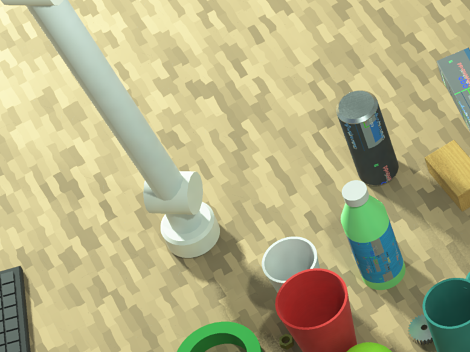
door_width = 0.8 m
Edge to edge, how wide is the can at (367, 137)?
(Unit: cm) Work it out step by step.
Distance ≈ 274.1 cm
Edges: (347, 144), (387, 131)
Size in the image = √((387 − 347)² + (144 − 131)²) = 42 px
Focal length ≈ 2200 px
Real size = distance × size in the image / focal length = 274.1 × 42 / 2200 = 5.2 cm
